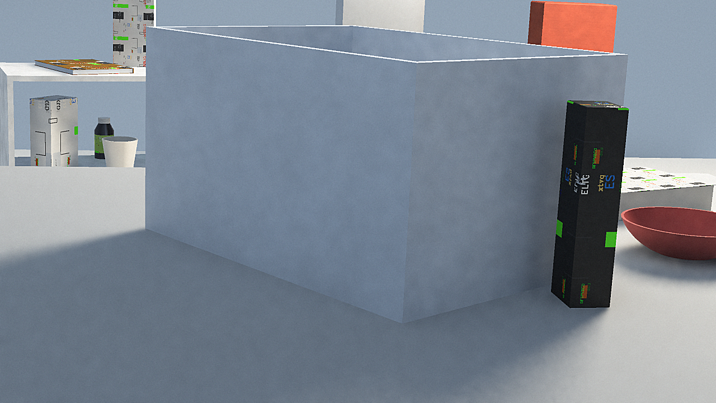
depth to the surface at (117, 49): 2.71 meters
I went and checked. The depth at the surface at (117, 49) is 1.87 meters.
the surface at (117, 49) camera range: 1.87 meters
